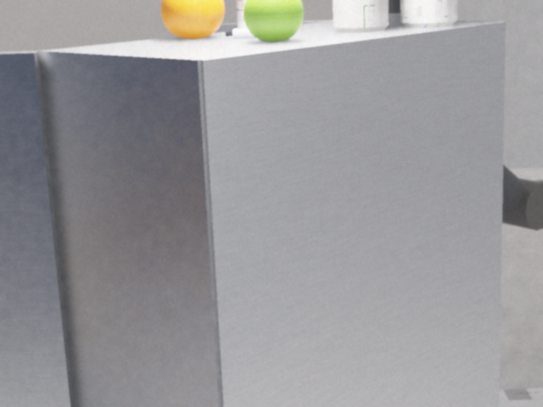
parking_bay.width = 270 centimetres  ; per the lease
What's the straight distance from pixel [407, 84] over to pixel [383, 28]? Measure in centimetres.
9.1 centimetres
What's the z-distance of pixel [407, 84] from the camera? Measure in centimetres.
103.7 centimetres
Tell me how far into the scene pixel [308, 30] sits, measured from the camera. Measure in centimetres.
116.5 centimetres
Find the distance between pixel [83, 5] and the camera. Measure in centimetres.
405.2 centimetres
